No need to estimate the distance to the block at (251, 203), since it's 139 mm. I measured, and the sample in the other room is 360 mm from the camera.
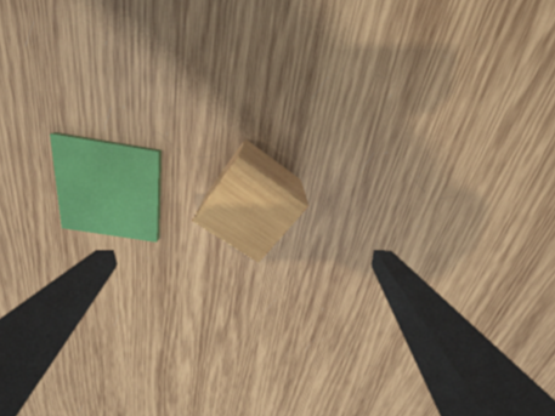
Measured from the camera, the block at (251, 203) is 139 mm away.
